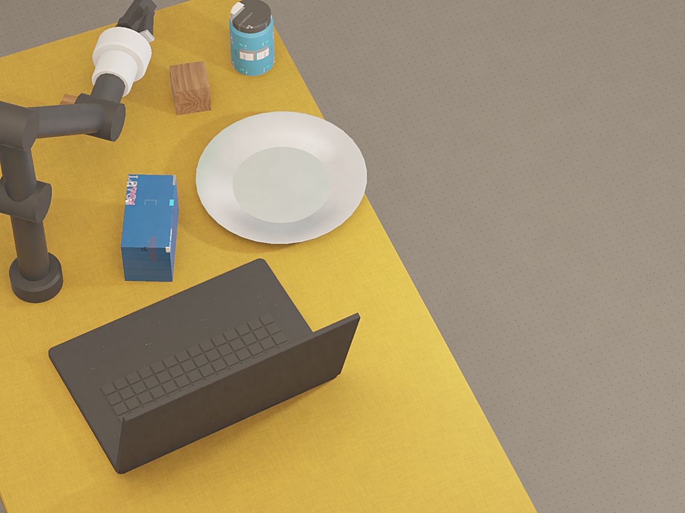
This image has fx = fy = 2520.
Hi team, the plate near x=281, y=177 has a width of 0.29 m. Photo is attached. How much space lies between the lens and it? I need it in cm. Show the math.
True span: about 29.0 cm (as stated)
Endpoints: (196, 177), (366, 177)
Apparent span = 366 - 196 = 170 px
Distance from the camera = focal length * true span / apparent span = 2520 * 29.0 / 170 = 429.9 cm
